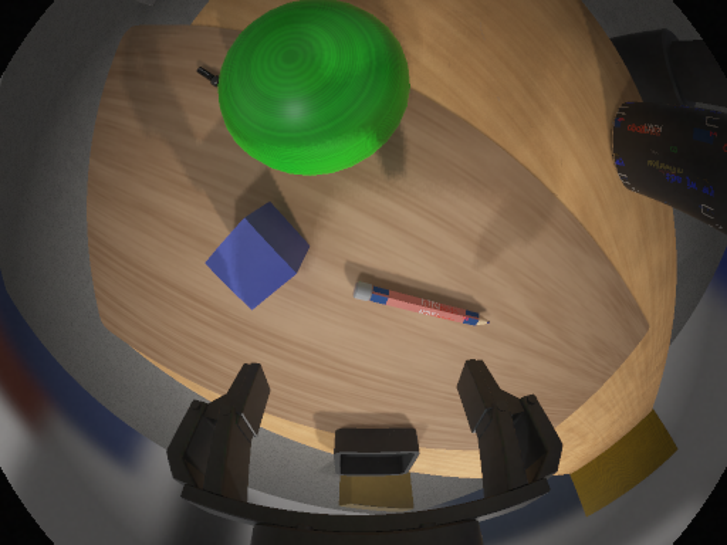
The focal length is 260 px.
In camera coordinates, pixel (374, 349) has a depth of 7.1 in.
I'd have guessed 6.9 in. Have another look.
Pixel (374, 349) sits 7.1 in from the camera.
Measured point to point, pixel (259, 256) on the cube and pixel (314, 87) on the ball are 3.1 in apart.
